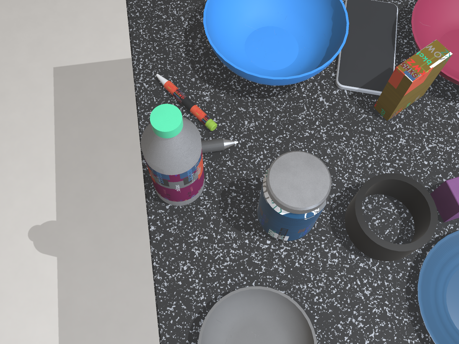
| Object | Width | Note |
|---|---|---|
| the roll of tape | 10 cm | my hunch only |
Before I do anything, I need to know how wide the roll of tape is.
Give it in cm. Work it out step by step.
Depth: about 54.7 cm
Endpoints: (358, 249), (422, 186)
Size in pixels = sqrt((422 - 358)^2 + (249 - 186)^2) = 90 px
Focal length: about 480 px
Actual size = depth * size in pixels / focal length = 54.7 * 90 / 480 = 10.3 cm
